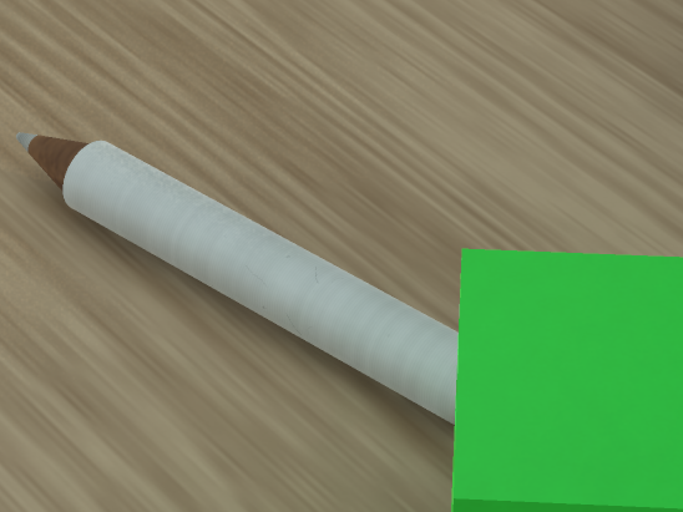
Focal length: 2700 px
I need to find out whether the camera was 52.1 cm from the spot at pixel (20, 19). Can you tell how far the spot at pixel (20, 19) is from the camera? Its depth is about 52.6 cm.
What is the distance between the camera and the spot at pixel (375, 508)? It's about 42 cm away.
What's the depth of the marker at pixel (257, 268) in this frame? Roughly 44.7 cm from the viewpoint.
